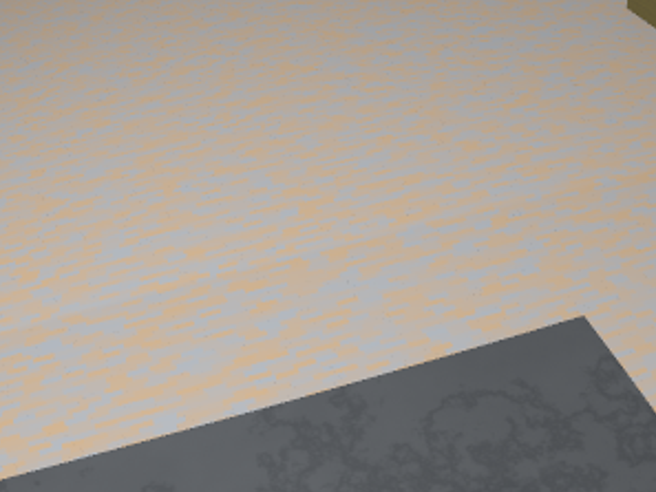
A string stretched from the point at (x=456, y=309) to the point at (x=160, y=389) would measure 64 centimetres.
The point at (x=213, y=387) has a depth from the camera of 162 centimetres.
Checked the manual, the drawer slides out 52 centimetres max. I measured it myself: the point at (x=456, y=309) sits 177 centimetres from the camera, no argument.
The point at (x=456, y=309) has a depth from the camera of 177 centimetres.
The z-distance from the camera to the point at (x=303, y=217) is 203 centimetres.
